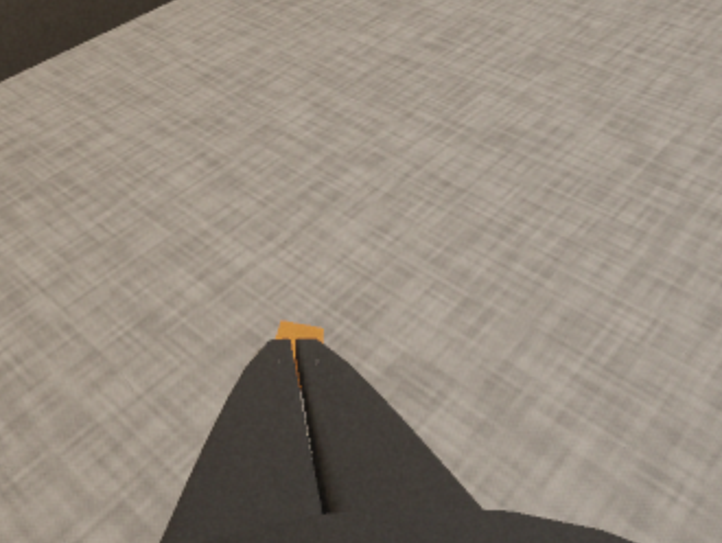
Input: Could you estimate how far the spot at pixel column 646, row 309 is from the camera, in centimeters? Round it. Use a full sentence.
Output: The spot at pixel column 646, row 309 has a depth from the camera of 37 centimetres.
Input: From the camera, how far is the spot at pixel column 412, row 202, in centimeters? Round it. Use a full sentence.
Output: The camera is separated from the spot at pixel column 412, row 202 by 42 centimetres.
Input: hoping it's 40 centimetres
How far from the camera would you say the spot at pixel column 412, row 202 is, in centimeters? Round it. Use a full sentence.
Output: In camera coordinates, the spot at pixel column 412, row 202 has a depth of 42 centimetres.
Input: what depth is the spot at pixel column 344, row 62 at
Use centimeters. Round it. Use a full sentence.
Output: In camera coordinates, the spot at pixel column 344, row 62 has a depth of 54 centimetres.
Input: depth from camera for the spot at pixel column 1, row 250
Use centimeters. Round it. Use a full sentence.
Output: Measured from the camera, the spot at pixel column 1, row 250 is 37 centimetres away.
